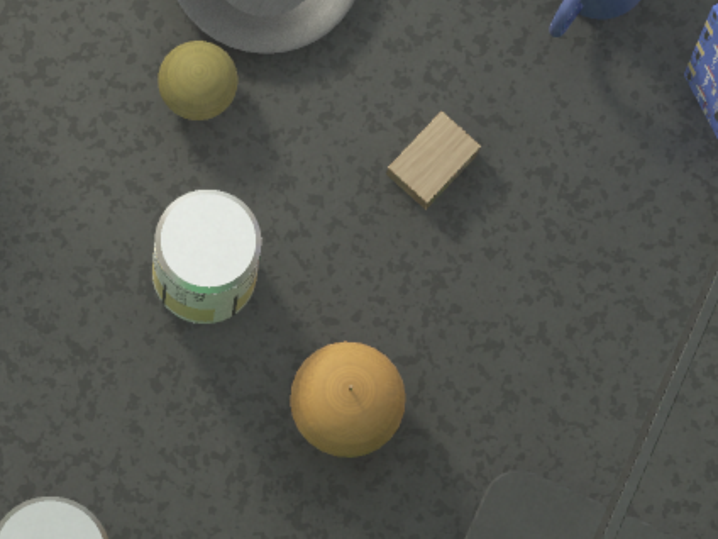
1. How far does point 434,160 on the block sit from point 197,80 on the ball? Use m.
Roughly 0.18 meters
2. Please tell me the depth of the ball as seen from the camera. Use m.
Roughly 4.23 meters
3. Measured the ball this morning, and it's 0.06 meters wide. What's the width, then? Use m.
0.06 meters
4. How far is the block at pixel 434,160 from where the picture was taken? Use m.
Roughly 4.63 meters
